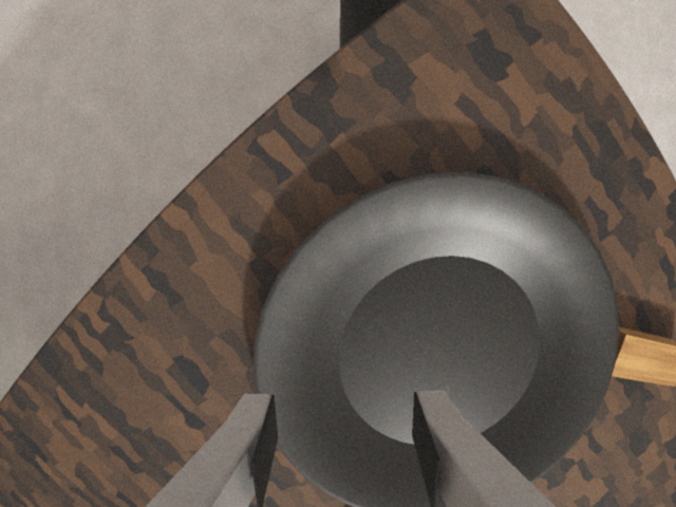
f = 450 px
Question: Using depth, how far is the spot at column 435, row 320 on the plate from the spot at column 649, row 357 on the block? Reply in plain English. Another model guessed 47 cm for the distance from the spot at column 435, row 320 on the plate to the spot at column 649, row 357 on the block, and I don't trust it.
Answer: Approximately 14.7 cm.

